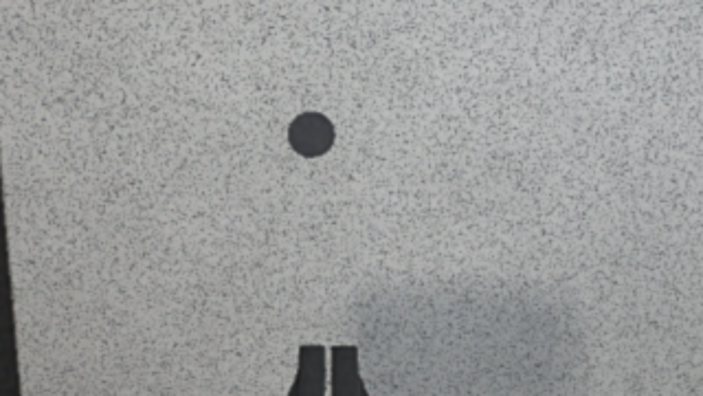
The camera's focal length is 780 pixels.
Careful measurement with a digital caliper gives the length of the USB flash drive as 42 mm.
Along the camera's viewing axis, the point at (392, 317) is 460 mm out.
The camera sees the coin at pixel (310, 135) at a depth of 408 mm.
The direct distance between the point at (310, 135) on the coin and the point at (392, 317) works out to 123 mm.
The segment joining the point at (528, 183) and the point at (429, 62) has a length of 89 mm.
